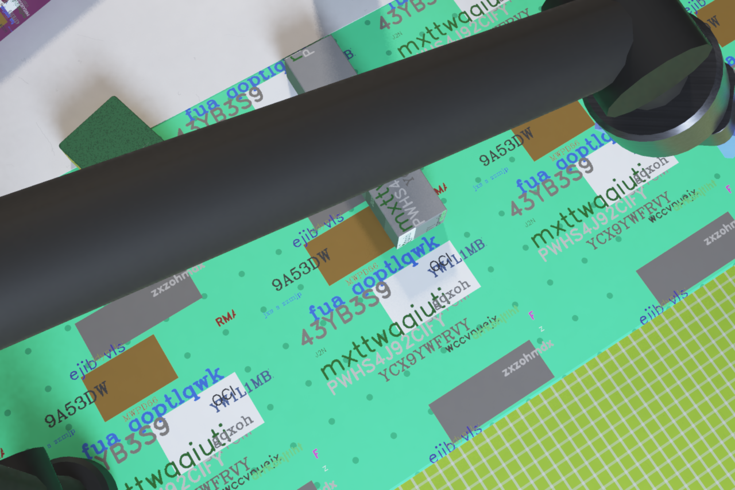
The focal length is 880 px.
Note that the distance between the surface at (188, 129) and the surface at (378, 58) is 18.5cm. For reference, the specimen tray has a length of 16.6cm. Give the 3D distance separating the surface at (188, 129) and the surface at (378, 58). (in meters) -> It's 0.185 m, as stated.
